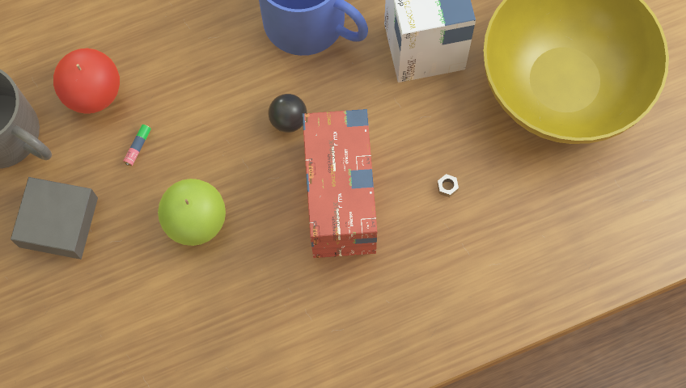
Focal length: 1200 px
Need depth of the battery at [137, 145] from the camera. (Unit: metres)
Around 1.229 m

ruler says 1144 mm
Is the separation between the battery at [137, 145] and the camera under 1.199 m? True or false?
True

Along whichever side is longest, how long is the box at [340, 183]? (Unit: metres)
Around 0.132 m

